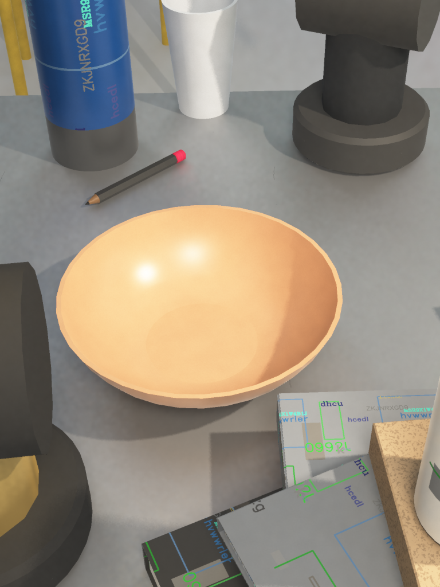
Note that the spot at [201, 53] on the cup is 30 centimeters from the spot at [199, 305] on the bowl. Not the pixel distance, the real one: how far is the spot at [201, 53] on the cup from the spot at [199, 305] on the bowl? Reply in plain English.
Straight-line distance, the spot at [201, 53] on the cup to the spot at [199, 305] on the bowl: 30 centimeters.
